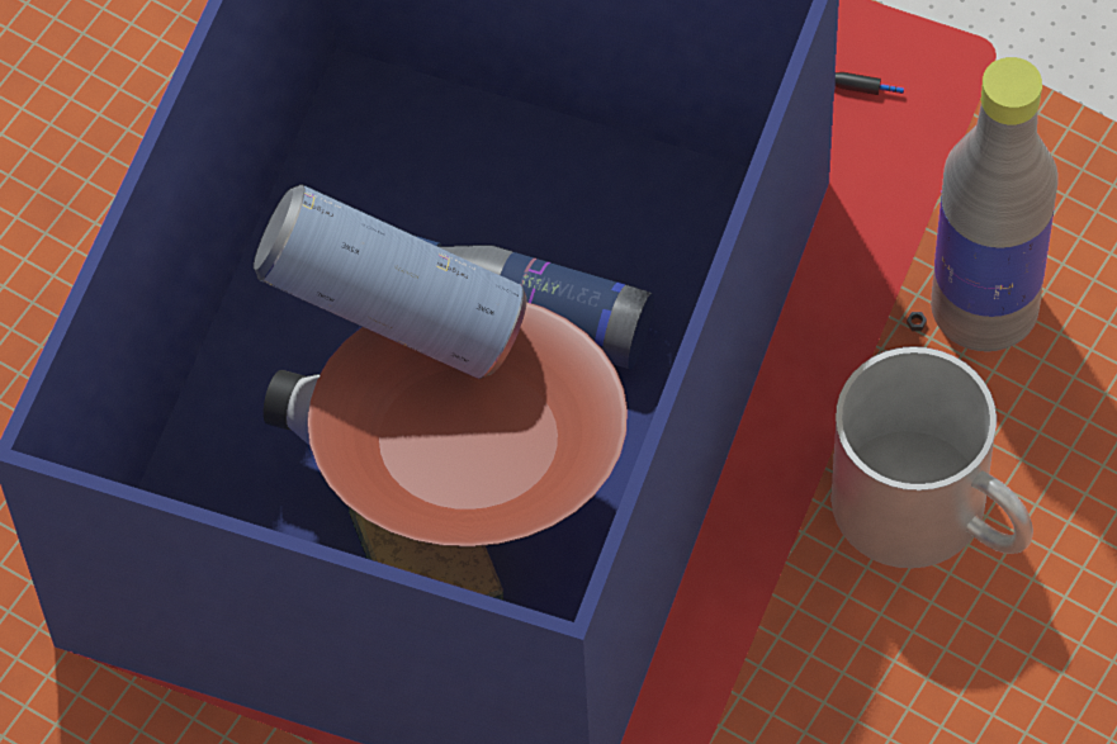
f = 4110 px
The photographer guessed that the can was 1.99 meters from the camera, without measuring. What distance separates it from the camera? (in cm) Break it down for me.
Actual span ≈ 5.2 cm
Endpoints: (370, 329), (412, 235)
Span in pixels = sqrt((412 - 370)^2 + (329 - 235)^2) = 103 px
Distance from the camera = focal length * actual span / span in pixels = 4110 * 5.2 / 103 = 207.5 cm
